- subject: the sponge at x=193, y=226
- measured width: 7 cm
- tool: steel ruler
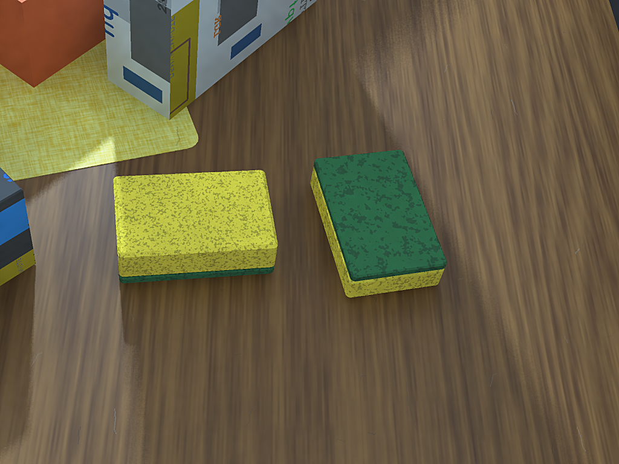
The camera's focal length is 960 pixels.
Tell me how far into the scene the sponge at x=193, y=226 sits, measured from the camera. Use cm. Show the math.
Real size ≈ 7.0 cm (given)
Edges: (193, 173), (199, 278)
Size in the image = sqrt((199 - 193)^2 + (278 - 173)^2) = 105 px
Depth = focal length * real size / size in the image = 960 * 7.0 / 105 = 64.0 cm
